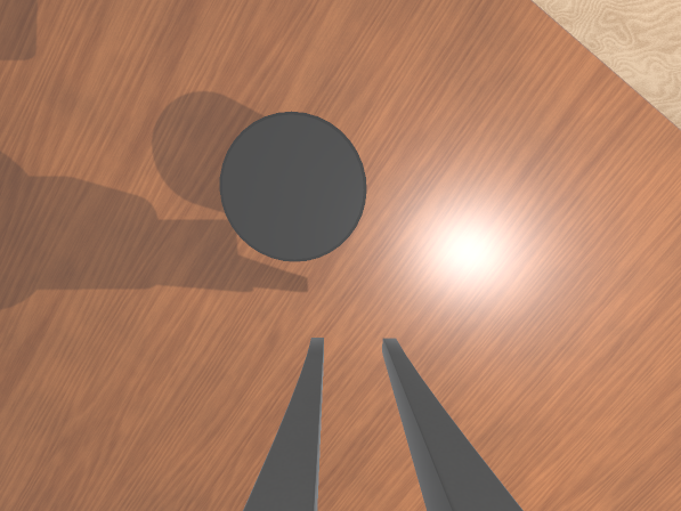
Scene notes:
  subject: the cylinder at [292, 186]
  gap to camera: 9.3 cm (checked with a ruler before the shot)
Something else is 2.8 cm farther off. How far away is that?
12.1 cm.
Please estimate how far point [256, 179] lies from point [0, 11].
Approximately 14.5 cm.
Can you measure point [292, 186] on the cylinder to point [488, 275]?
Approximately 11.6 cm.
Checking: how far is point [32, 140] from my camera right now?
Approximately 14.2 cm.
